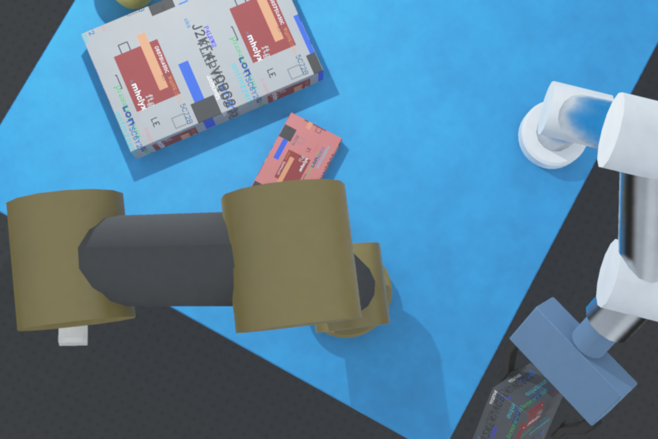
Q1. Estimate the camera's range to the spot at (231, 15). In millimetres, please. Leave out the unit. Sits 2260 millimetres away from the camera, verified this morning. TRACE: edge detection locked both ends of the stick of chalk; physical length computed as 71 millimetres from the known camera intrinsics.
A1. 2260

